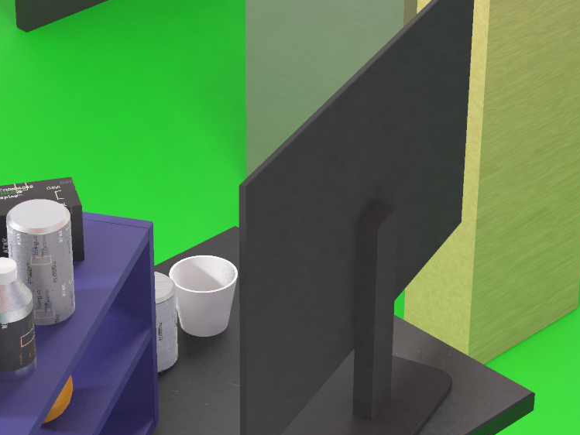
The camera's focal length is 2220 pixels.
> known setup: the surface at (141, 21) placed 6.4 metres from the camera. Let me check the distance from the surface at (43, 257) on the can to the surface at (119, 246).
0.24 metres
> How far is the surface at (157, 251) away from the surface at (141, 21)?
1.24 metres
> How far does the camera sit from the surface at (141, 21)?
6.4 metres
